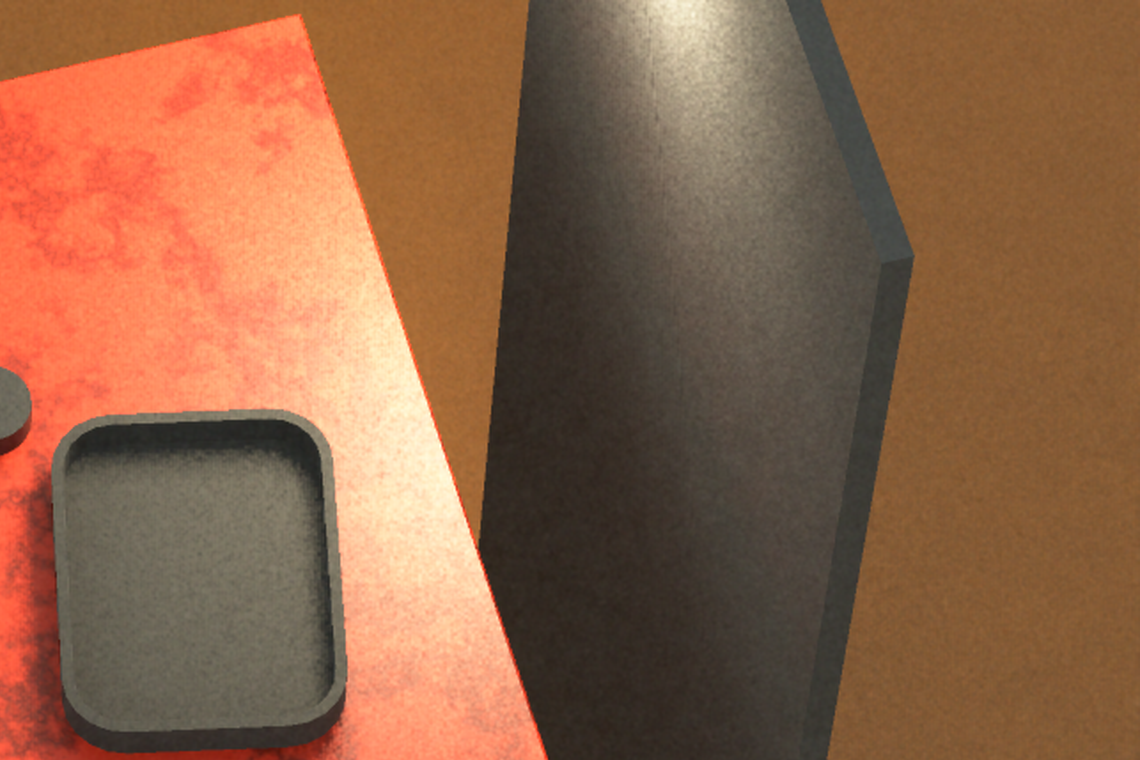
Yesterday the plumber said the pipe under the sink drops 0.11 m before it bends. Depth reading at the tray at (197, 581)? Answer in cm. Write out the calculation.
Real span ≈ 18.2 cm
Endpoints: (57, 588), (341, 573)
Apparent span = sqrt((341 - 57)^2 + (588 - 573)^2) = 284 px
Focal length ≈ 8540 px
Distance = focal length * real span / apparent span = 8540 * 18.2 / 284 = 547.3 cm
